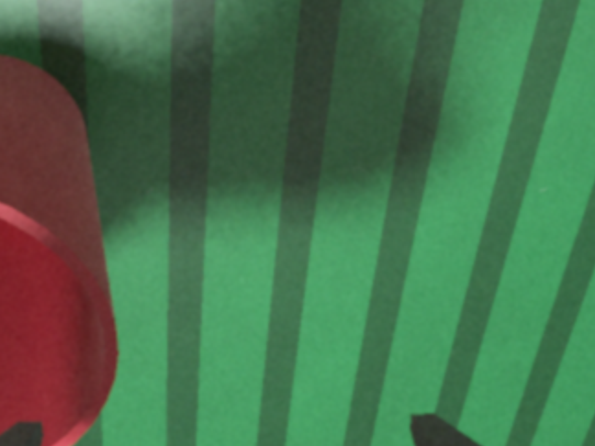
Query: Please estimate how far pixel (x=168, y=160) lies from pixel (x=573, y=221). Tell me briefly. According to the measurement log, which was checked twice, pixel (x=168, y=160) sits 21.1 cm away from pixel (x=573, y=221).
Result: 21.1 cm
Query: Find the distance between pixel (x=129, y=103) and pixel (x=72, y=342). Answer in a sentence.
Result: It comes to 11.7 cm.
